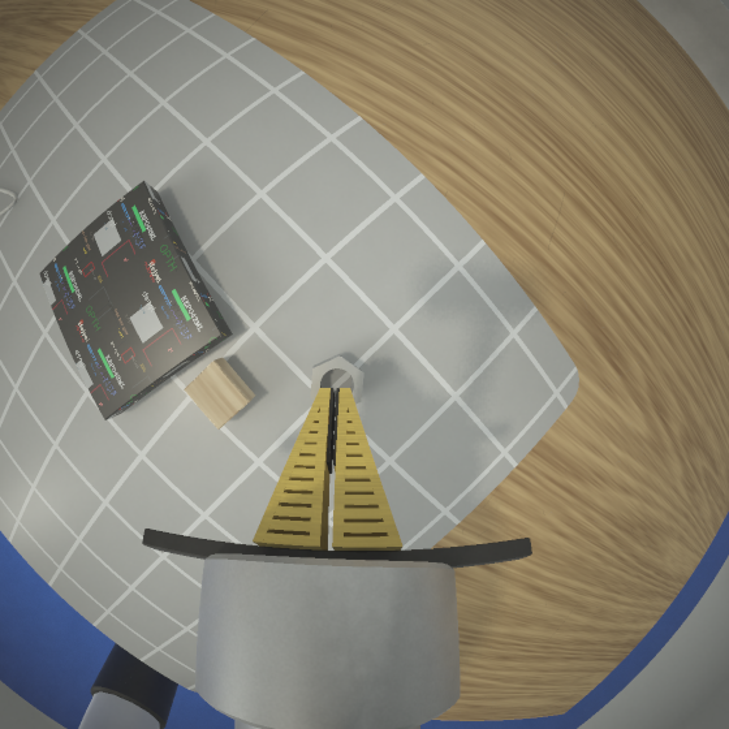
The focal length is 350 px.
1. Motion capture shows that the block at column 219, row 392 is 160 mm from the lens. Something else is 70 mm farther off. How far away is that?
230 mm
